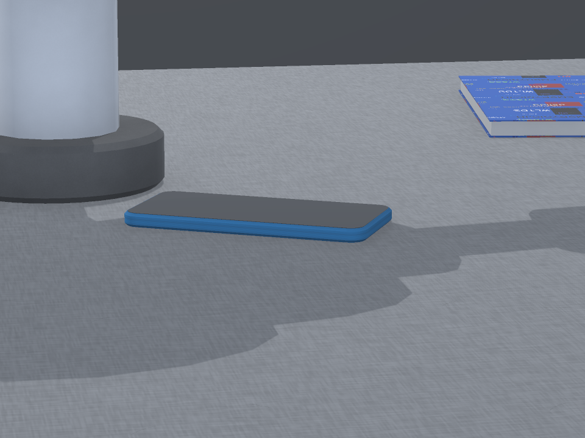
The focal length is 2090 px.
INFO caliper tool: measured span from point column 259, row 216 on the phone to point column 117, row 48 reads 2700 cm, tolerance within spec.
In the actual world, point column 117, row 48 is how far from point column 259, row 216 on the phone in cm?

I think there's been a mix-up: it looks like 18.7 cm, not 2700 cm.

